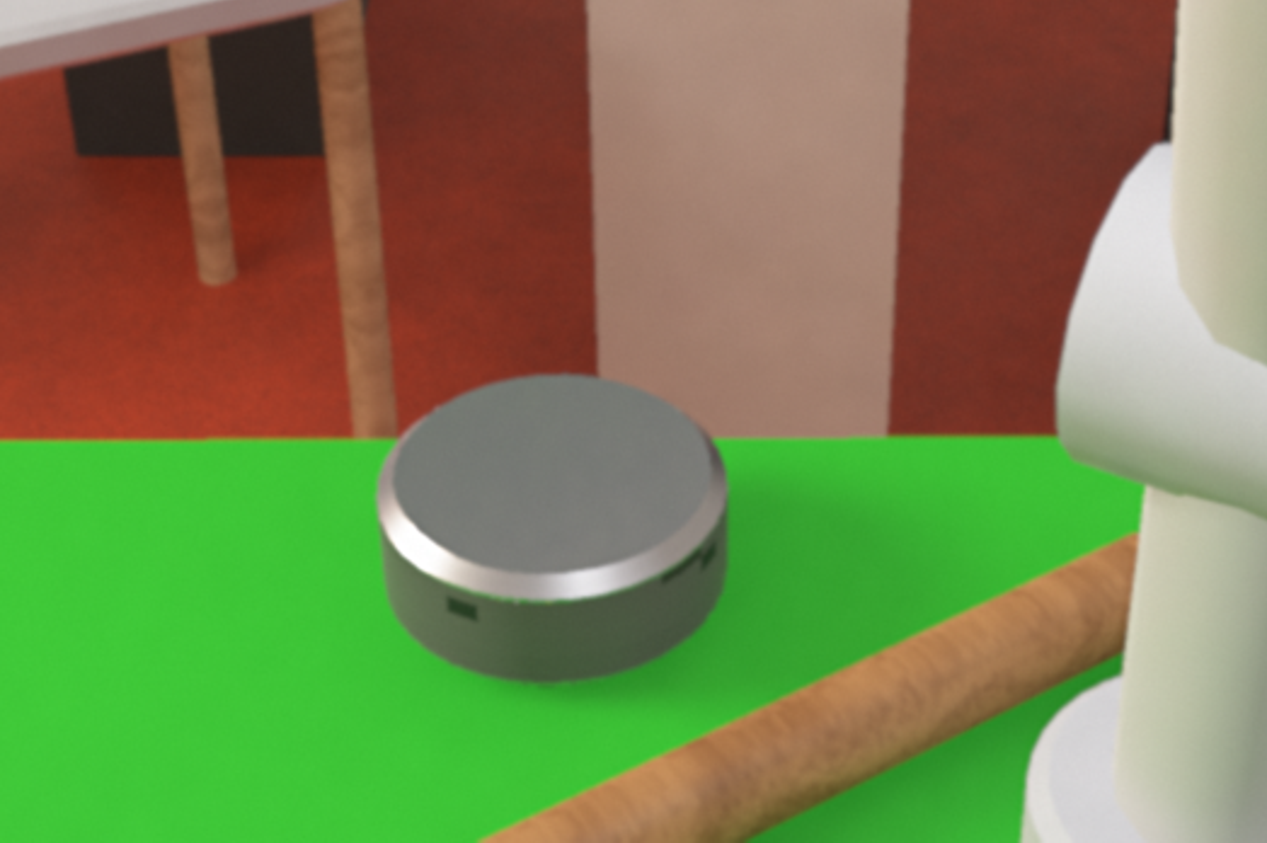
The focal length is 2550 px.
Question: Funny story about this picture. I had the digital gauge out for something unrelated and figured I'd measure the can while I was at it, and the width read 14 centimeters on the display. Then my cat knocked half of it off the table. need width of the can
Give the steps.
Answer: True size ≈ 14.0 cm (your figure)
Answer: 14.0 cm
